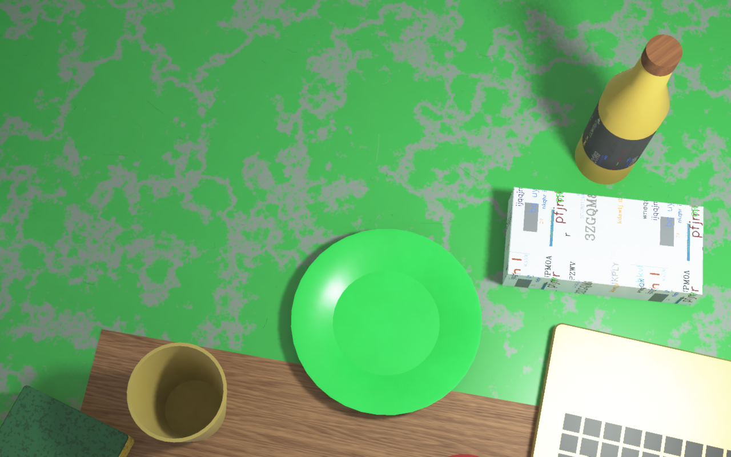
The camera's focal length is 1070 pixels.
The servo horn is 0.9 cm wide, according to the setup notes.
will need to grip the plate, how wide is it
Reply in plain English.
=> I'd say 18.2 cm.
